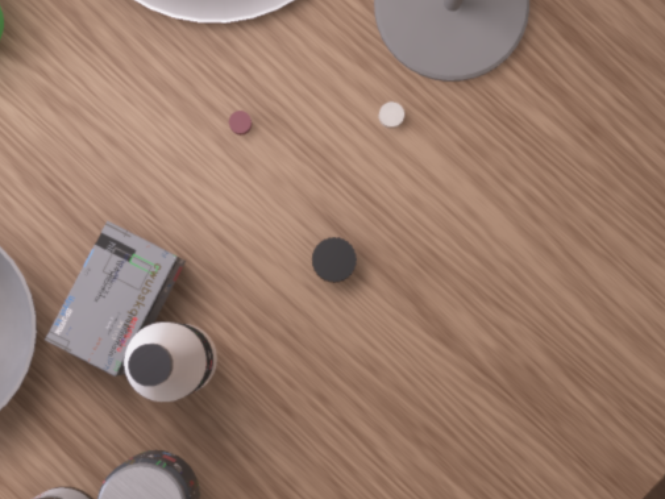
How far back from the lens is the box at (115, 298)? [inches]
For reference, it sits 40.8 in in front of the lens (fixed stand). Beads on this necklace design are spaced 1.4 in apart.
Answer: In camera coordinates, the box at (115, 298) has a depth of 40.8 in.
